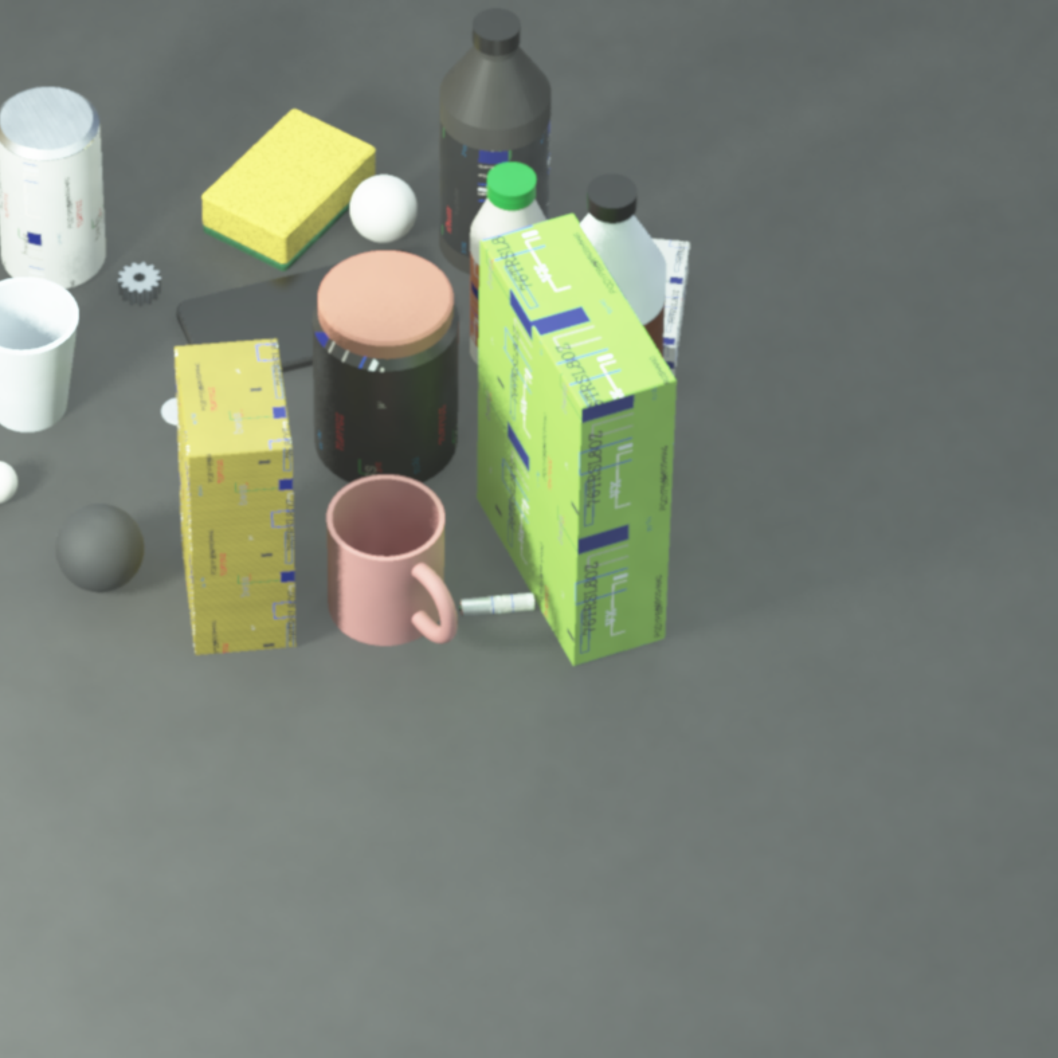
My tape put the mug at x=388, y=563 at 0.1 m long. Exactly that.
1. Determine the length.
0.1 m end to end.
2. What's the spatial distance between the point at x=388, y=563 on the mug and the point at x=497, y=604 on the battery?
0.09 m
